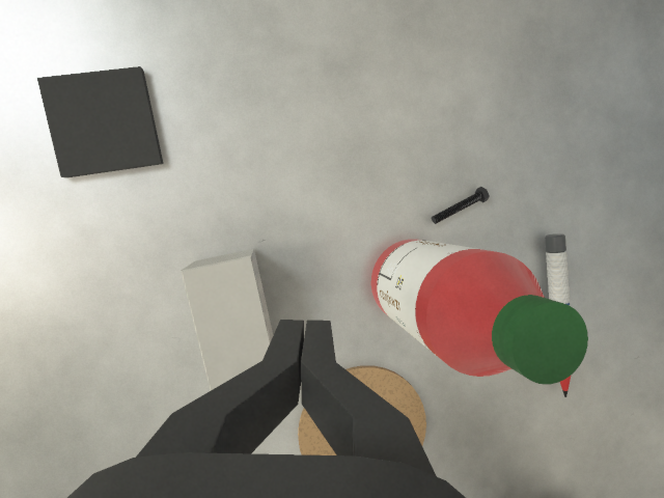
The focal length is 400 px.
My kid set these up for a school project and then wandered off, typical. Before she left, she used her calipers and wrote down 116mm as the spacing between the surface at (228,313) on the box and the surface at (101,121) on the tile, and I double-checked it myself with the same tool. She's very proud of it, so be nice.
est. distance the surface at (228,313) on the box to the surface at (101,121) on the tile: 116mm
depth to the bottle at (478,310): 137mm
